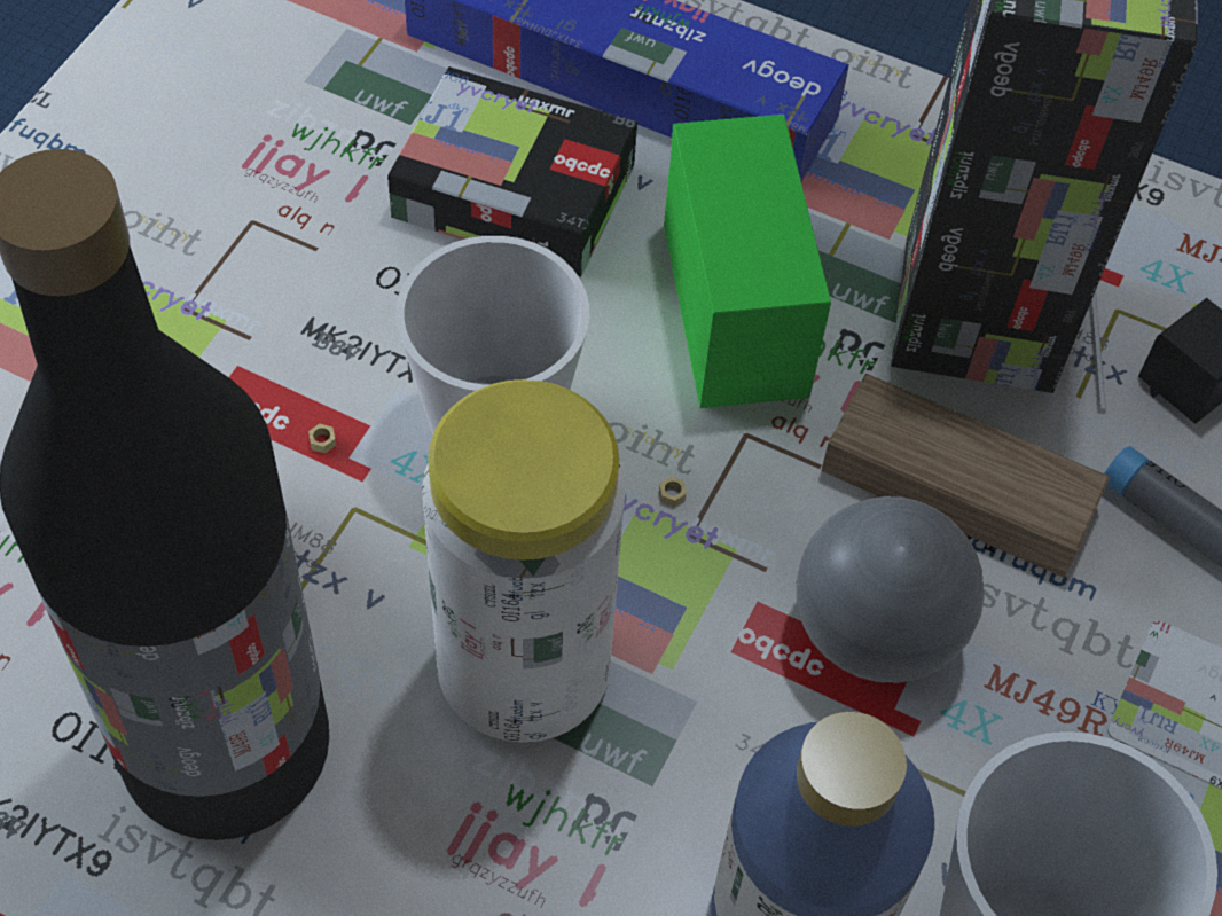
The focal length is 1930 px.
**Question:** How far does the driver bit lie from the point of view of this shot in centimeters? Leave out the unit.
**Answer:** 78.7

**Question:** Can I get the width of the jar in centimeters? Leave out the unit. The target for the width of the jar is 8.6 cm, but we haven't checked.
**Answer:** 6

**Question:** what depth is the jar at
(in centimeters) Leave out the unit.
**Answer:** 58

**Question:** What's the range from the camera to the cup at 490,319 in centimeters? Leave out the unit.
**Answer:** 75.1

